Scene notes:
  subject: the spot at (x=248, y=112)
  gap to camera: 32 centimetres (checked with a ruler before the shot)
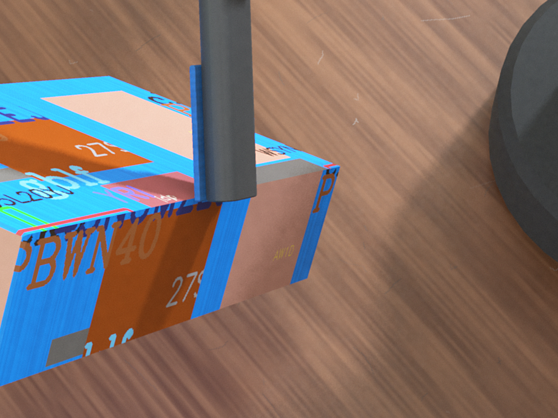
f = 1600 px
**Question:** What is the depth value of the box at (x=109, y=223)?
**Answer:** The box at (x=109, y=223) sits 29.2 centimetres from the camera.

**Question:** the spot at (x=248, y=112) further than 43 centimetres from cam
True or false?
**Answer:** False

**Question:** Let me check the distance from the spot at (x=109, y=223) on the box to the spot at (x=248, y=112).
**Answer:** A string stretched from the spot at (x=109, y=223) on the box to the spot at (x=248, y=112) would measure 4.4 centimetres.

